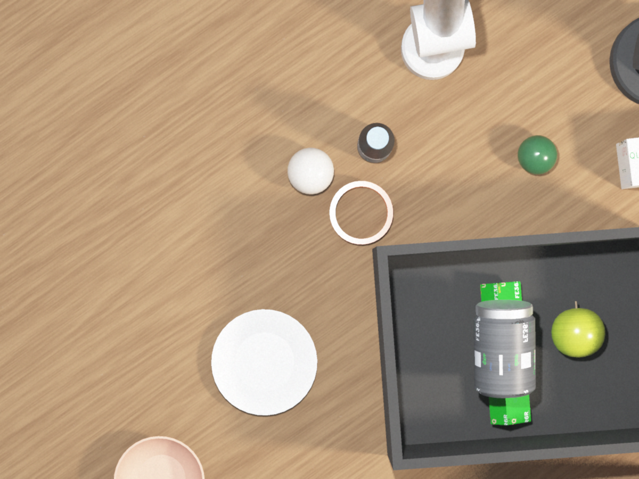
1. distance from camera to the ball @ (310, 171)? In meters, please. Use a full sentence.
The camera sees the ball @ (310, 171) at a depth of 2.1 m.
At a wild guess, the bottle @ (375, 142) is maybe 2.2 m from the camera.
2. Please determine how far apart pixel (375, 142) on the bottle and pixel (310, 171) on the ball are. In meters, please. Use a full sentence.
As the crow flies, pixel (375, 142) on the bottle to pixel (310, 171) on the ball is 0.11 m.
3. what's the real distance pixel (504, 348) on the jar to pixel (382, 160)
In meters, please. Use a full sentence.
The Euclidean distance from pixel (504, 348) on the jar to pixel (382, 160) measures 0.33 m.
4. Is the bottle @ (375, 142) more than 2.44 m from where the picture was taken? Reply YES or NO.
NO
